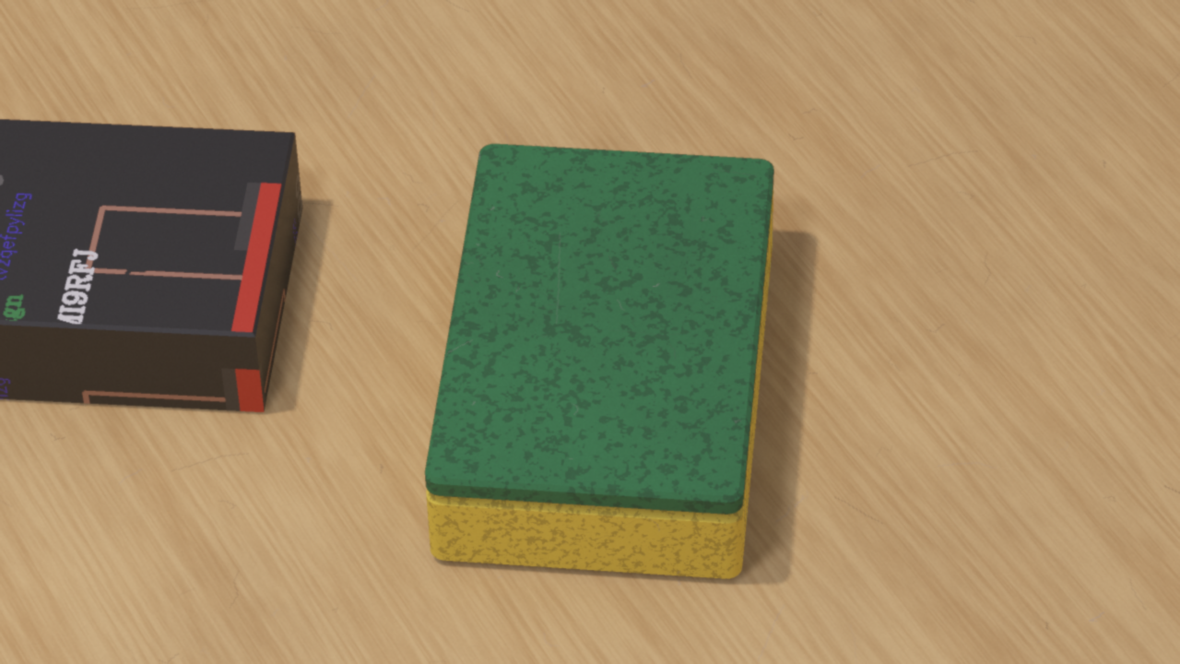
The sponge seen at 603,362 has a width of 7 cm.
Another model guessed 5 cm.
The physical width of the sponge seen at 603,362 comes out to 7 cm.
